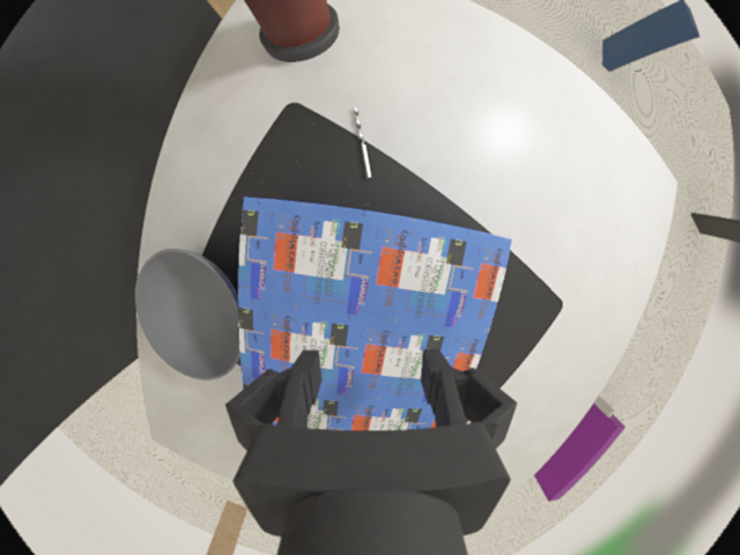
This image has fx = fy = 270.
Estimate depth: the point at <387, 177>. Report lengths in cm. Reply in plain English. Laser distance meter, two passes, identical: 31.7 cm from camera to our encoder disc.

In camera coordinates, the point at <387, 177> has a depth of 25.9 centimeters.

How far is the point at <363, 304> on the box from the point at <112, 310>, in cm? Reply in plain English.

A straight line from the point at <363, 304> on the box to the point at <112, 310> would be 61.7 centimeters long.

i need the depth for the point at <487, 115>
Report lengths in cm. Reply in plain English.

In camera coordinates, the point at <487, 115> has a depth of 24.1 centimeters.

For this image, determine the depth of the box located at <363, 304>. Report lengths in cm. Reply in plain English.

The distance from the camera to the box located at <363, 304> is 19.8 centimeters.

